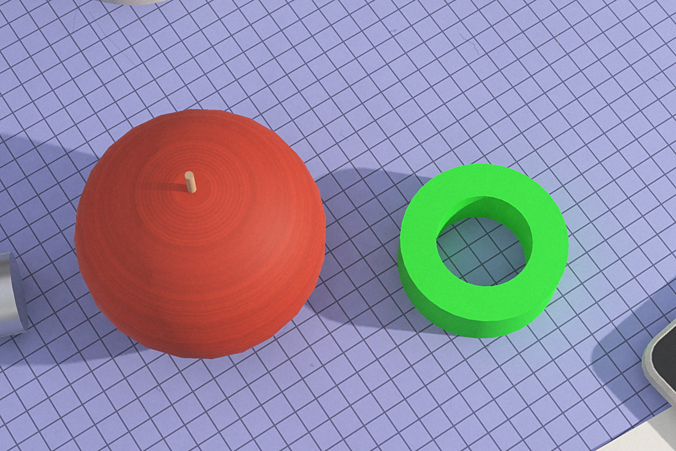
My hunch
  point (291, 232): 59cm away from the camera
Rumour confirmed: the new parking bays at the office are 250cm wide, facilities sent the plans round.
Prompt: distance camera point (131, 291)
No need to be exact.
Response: Around 43cm.

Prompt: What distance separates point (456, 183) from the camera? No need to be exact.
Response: Around 49cm.

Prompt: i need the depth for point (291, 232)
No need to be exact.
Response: Around 44cm.

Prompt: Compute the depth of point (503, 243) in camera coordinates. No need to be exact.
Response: Around 50cm.

